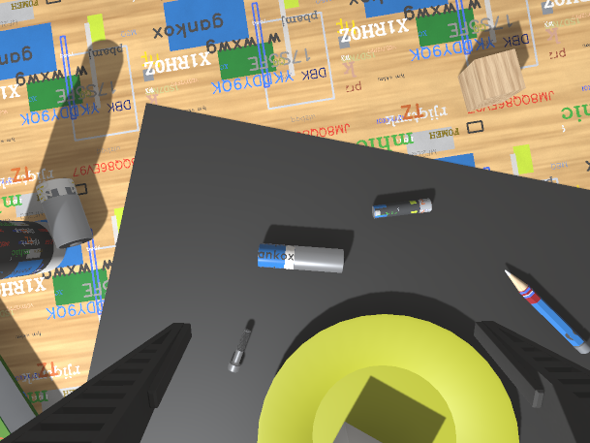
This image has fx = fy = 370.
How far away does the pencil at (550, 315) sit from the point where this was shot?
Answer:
Its depth is about 0.282 meters.
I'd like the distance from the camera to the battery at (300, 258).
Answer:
Somewhere near 0.278 meters.
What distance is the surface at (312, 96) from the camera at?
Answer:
About 0.299 meters.
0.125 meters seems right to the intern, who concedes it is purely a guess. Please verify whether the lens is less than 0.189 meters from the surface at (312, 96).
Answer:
no
